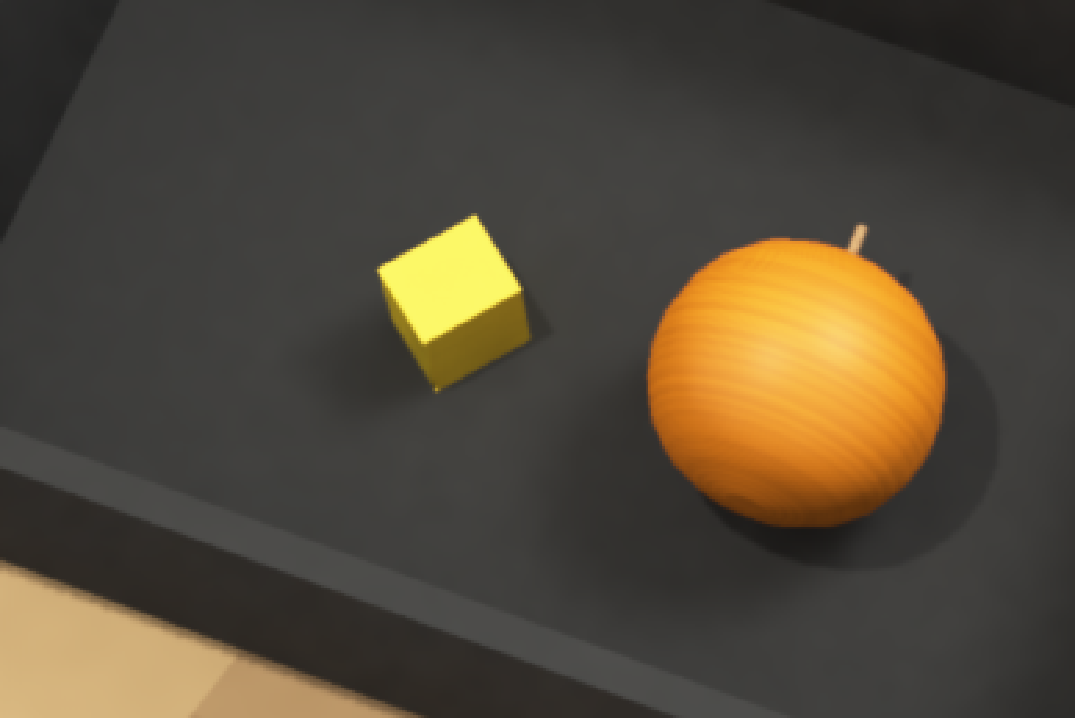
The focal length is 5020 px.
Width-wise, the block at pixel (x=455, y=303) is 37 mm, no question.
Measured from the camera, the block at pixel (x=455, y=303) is 1559 mm away.
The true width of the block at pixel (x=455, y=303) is 37 mm.
